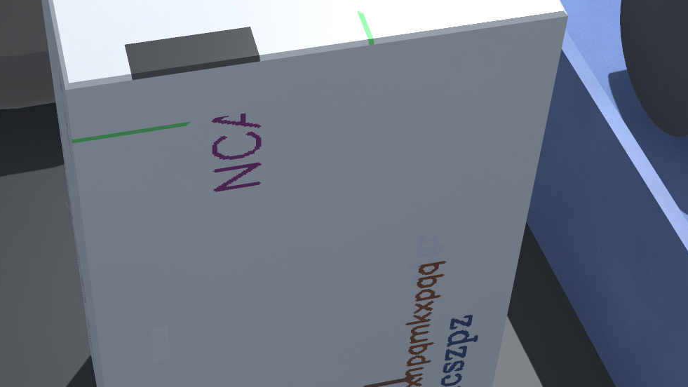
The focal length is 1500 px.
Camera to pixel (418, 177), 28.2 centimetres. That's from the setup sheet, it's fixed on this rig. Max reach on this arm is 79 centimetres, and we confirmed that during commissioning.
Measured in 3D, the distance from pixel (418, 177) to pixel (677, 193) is 18.3 centimetres.
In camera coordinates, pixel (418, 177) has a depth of 28.2 centimetres.
